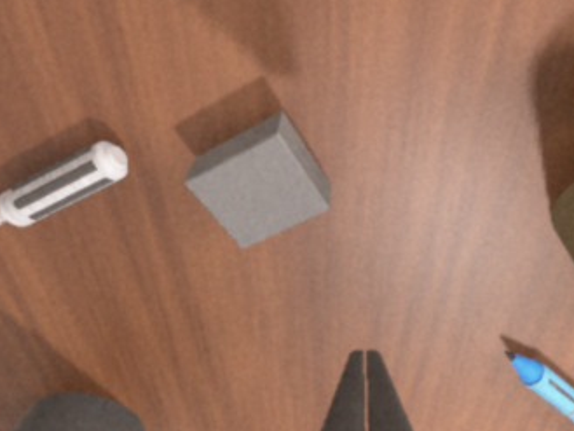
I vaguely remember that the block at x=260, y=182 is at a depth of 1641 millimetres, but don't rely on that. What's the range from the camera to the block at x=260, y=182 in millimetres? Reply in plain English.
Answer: The distance from the camera to the block at x=260, y=182 is 159 millimetres.
